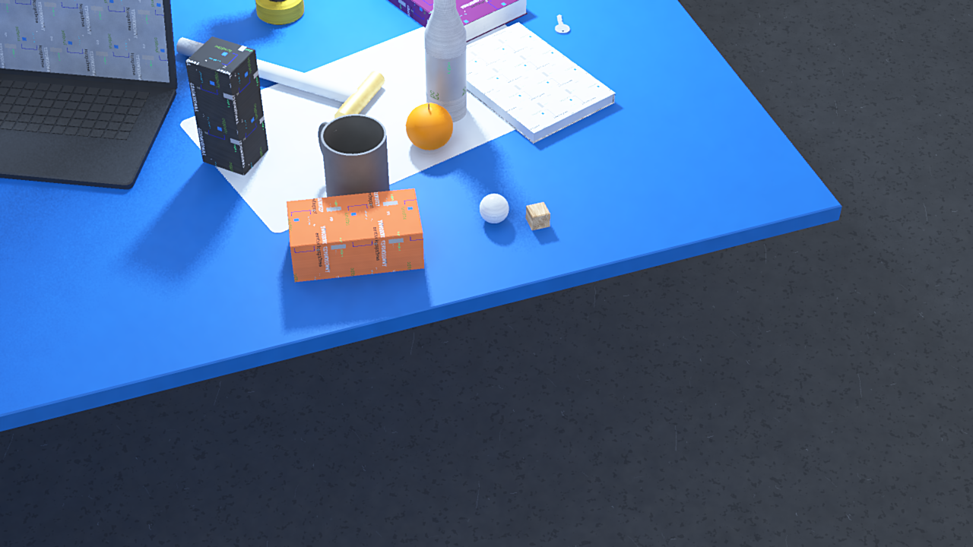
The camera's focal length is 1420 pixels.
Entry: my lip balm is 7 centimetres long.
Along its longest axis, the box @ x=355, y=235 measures 17 centimetres.
